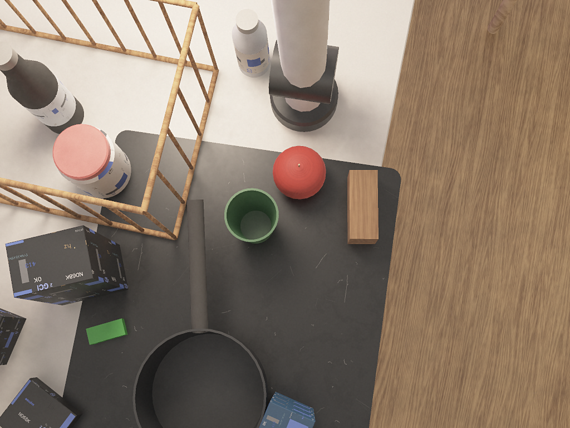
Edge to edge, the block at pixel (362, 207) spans 0.042 metres.
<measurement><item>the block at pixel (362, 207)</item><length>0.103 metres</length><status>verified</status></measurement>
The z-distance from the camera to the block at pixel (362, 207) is 0.981 metres.
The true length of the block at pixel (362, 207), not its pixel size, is 0.103 metres.
